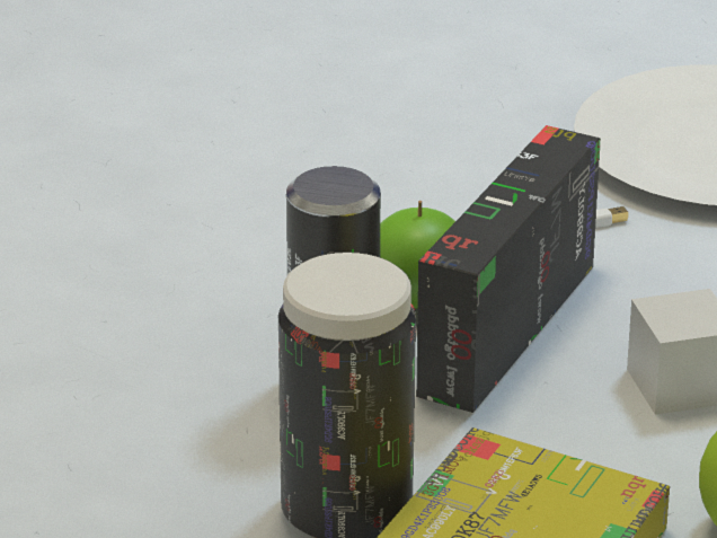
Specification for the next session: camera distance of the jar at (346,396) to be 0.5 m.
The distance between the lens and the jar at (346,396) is 1.3 m.
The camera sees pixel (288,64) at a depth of 1.9 m.
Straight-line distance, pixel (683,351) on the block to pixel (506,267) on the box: 0.1 m.
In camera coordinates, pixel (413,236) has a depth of 1.6 m.
